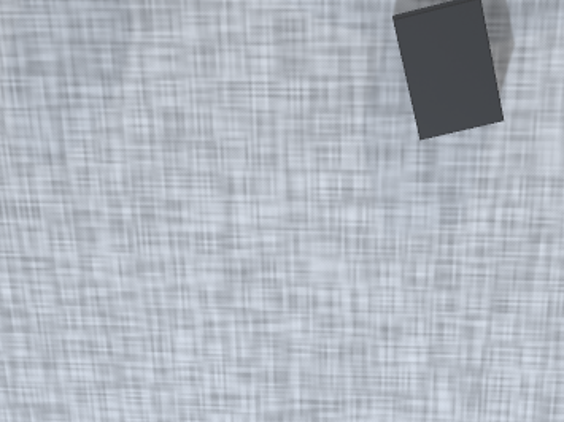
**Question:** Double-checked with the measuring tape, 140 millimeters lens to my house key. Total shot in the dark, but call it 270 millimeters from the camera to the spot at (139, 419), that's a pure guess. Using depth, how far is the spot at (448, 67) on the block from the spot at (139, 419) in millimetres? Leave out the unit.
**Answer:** 158

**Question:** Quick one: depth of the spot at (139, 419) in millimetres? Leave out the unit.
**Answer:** 275

